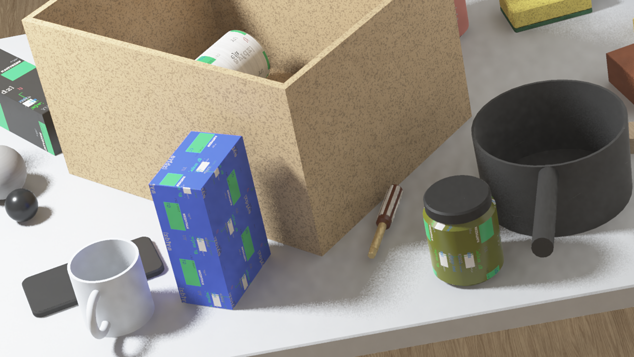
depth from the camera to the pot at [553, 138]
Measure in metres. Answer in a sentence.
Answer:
The distance between the lens and the pot at [553, 138] is 2.09 m.
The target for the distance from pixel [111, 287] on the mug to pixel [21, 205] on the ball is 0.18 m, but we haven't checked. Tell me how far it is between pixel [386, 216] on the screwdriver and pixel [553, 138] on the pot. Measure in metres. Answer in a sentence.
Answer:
The Euclidean distance from pixel [386, 216] on the screwdriver to pixel [553, 138] on the pot measures 0.22 m.
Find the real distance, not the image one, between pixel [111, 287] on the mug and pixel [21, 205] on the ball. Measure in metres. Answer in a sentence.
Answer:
Going straight from pixel [111, 287] on the mug to pixel [21, 205] on the ball covers 0.27 m.
